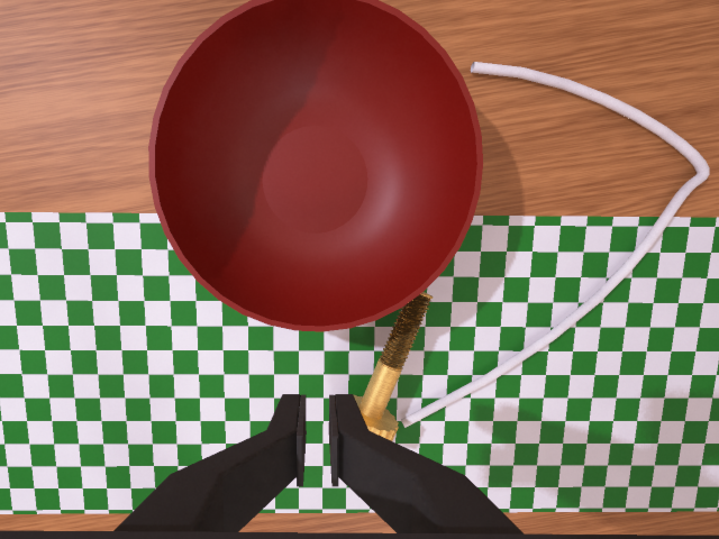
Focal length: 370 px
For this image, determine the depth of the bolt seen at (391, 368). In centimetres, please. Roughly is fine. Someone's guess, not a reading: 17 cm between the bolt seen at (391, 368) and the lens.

About 23 cm

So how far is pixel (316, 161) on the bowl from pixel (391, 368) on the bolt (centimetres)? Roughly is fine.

About 14 cm

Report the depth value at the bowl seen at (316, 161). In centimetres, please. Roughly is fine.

About 23 cm

